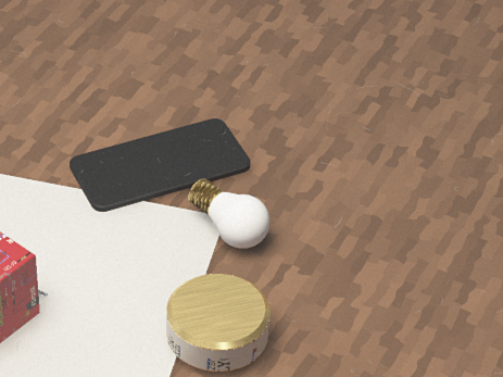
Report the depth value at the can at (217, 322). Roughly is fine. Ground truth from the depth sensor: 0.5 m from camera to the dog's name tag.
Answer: About 1.3 m.
